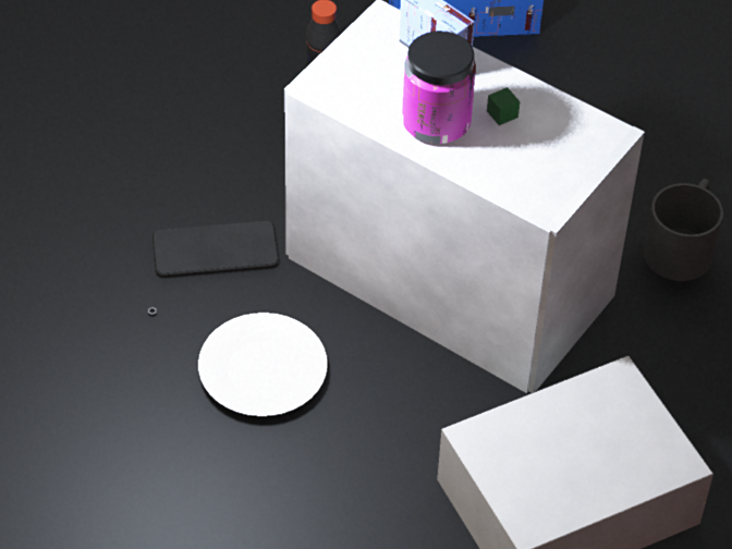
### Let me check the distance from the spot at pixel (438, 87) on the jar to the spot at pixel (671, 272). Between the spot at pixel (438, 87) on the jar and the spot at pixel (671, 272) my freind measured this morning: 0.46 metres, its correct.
0.46 metres

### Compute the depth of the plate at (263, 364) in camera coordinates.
2.41 metres

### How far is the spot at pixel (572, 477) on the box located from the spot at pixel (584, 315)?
0.27 metres

